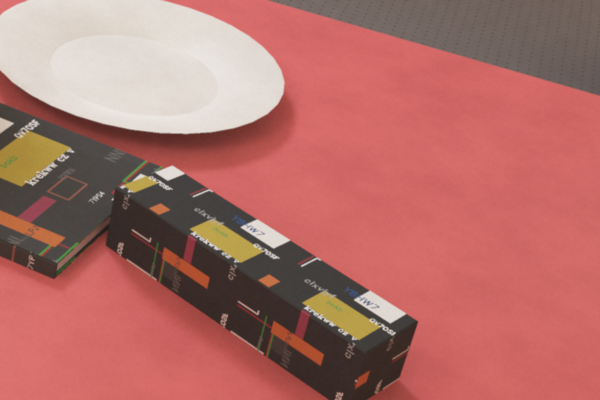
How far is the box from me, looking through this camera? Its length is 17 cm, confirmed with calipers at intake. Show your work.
Real size ~ 17.0 cm (your figure)
Opposite edges: (114, 195), (399, 377)
Size in the image = sqrt((399 - 114)**2 + (377 - 195)**2) = 338 px
Focal length ~ 1410 px
Distance from the camera = focal length * real size / size in the image = 1410 * 17.0 / 338 = 70.9 cm
